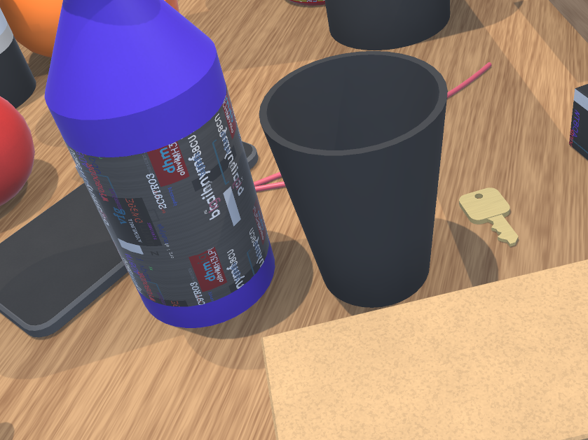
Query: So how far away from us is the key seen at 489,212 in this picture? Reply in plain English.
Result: The z-distance from the camera to the key seen at 489,212 is 0.329 meters.
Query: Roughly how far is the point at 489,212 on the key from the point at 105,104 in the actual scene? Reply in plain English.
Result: The segment joining the point at 489,212 on the key and the point at 105,104 has a length of 0.188 meters.
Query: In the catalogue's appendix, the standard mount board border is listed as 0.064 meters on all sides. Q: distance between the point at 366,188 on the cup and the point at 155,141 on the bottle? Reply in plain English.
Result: Measured point to point, the point at 366,188 on the cup and the point at 155,141 on the bottle are 0.077 meters apart.
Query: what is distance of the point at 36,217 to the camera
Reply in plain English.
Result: The point at 36,217 has a depth from the camera of 0.383 meters.
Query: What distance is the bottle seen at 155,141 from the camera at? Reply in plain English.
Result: The depth of the bottle seen at 155,141 is 0.245 meters.
